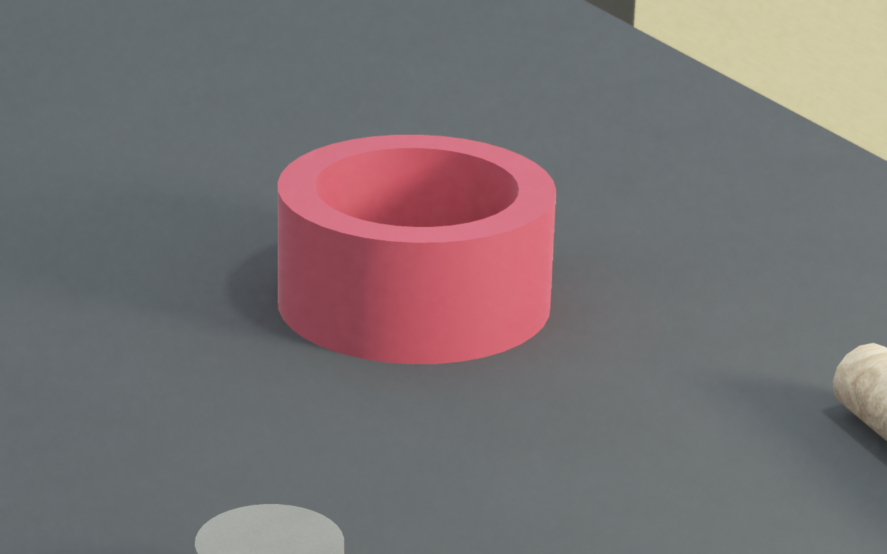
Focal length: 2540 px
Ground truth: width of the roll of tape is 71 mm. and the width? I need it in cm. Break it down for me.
True span = 7.1 cm (as stated)
There's nothing to calculate: the width is 7.1 cm.
